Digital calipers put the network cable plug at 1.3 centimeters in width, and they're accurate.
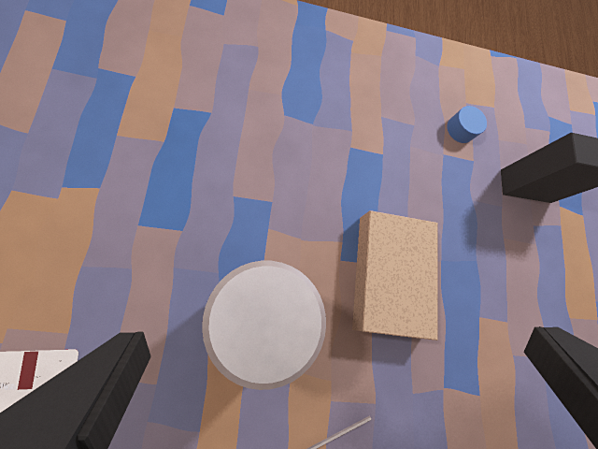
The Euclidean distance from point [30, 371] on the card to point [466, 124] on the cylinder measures 47.1 centimeters.
